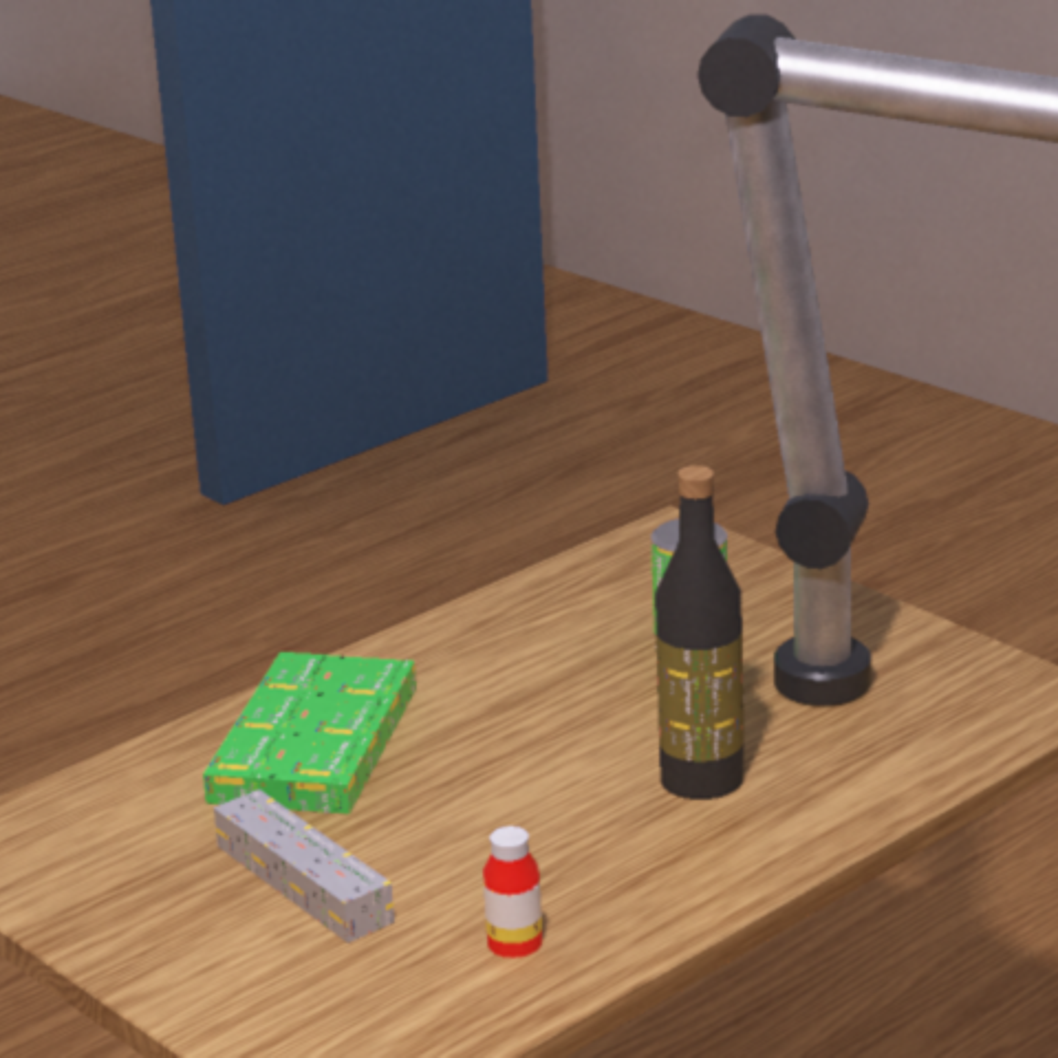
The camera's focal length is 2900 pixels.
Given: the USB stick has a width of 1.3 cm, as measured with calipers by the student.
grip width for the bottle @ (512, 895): 4 cm
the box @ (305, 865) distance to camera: 241 cm
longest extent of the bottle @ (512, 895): 11 cm
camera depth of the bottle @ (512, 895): 233 cm
